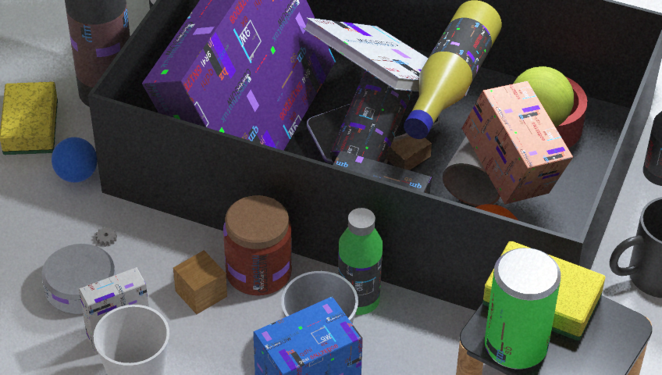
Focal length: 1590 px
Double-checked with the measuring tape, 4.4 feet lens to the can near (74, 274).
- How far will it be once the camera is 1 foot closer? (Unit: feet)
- 3.4 feet
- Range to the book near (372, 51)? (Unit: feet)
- 4.7 feet
